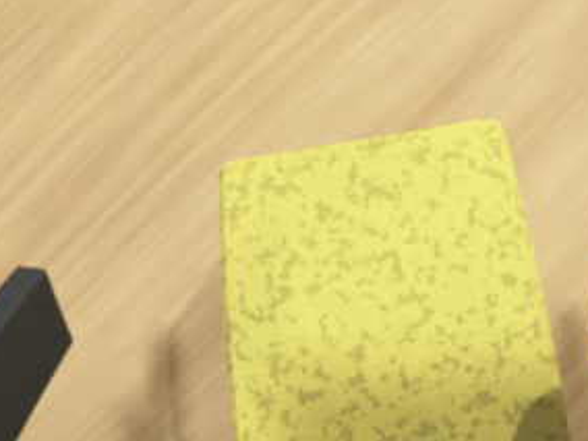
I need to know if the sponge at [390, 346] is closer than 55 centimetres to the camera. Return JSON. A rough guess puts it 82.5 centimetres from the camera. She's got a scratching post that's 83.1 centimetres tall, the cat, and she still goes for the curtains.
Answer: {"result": true}
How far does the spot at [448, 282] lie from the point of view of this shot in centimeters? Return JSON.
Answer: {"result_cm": 11.3}
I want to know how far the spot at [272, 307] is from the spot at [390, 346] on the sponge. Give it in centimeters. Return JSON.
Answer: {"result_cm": 2.7}
